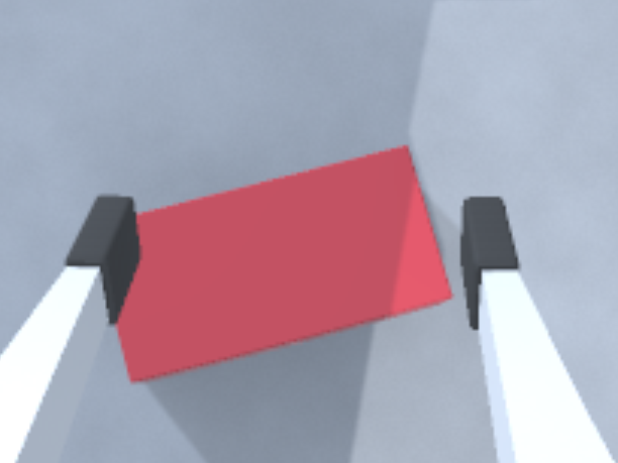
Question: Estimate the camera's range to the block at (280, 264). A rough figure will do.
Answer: 24 centimeters

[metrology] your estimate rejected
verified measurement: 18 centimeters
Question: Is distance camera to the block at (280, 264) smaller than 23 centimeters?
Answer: Yep

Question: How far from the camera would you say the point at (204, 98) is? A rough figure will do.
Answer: 20 centimeters

